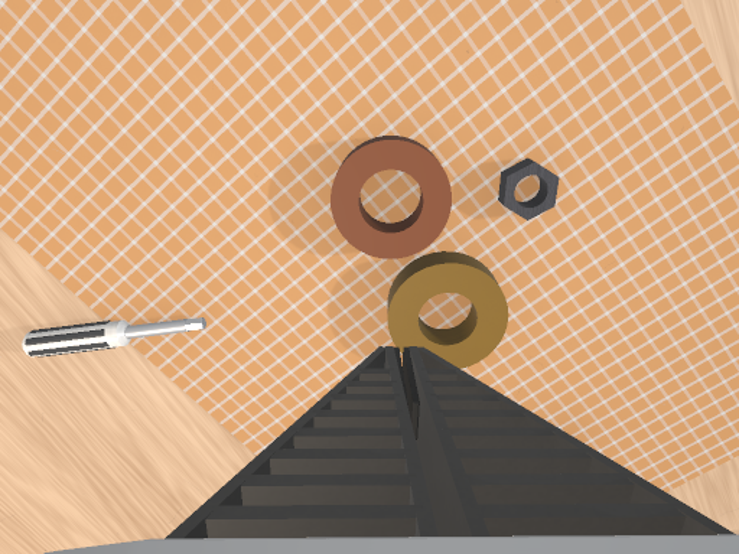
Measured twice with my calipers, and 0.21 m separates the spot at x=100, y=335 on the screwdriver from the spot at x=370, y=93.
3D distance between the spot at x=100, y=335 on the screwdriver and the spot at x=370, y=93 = 0.21 m.
